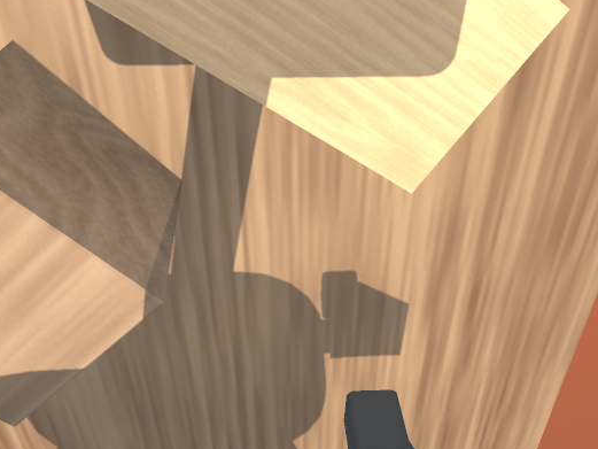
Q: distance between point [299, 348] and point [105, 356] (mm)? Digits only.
66
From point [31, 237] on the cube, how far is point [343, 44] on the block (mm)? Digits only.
68
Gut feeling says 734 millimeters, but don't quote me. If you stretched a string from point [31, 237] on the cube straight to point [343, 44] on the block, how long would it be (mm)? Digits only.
68
